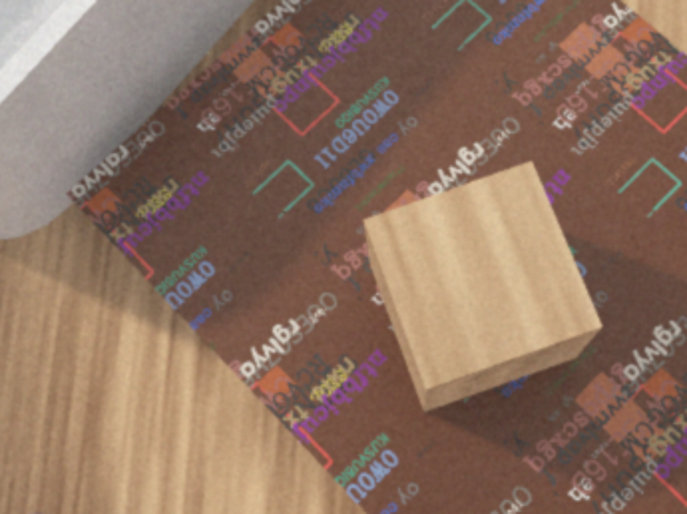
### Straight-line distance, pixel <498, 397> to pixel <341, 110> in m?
0.07 m

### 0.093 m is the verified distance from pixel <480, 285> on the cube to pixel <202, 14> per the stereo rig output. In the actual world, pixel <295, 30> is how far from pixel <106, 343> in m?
0.081 m

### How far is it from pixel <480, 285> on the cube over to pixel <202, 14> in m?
0.093 m

